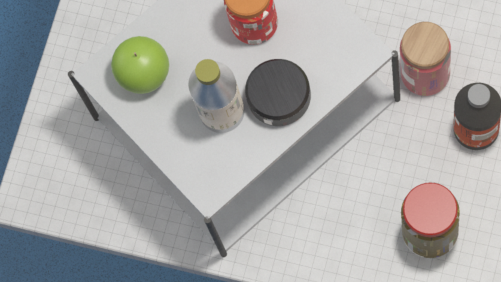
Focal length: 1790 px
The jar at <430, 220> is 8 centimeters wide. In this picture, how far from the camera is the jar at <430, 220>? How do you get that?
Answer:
Physical size ≈ 8.0 cm (given)
Endpoints: (401, 220), (458, 220)
Size in the image = 458 - 401 = 57 px
Distance from the camera = focal length * physical size / size in the image = 1790 * 8.0 / 57 = 251.2 cm
